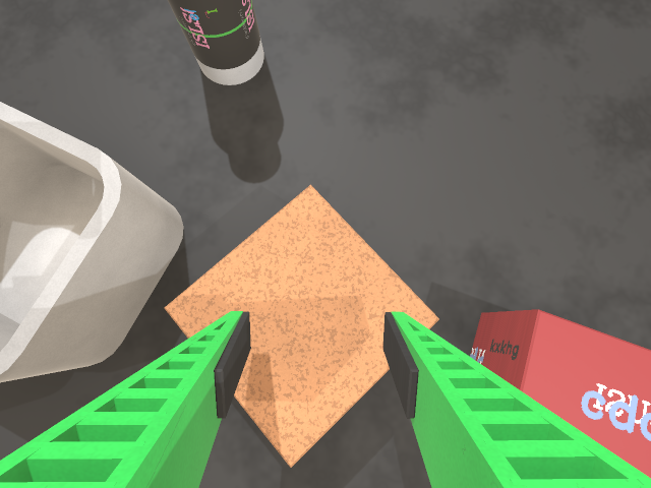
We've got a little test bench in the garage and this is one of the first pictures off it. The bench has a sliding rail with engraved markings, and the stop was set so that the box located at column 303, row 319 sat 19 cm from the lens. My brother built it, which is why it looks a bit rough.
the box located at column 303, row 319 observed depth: 19 cm
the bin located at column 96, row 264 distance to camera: 19 cm
